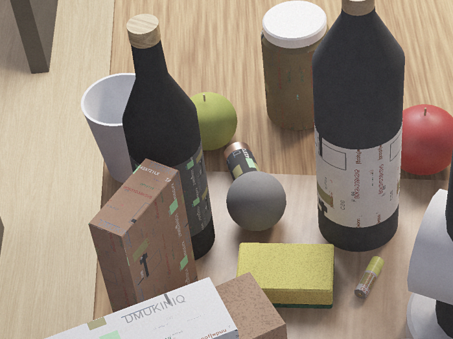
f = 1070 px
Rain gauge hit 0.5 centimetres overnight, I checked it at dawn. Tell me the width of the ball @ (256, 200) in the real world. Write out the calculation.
Depth: about 116.8 cm
Edges: (226, 200), (286, 200)
Size in pixels = 286 - 226 = 60 px
Real size = depth * size in pixels / focal length = 116.8 * 60 / 1070 = 6.5 cm
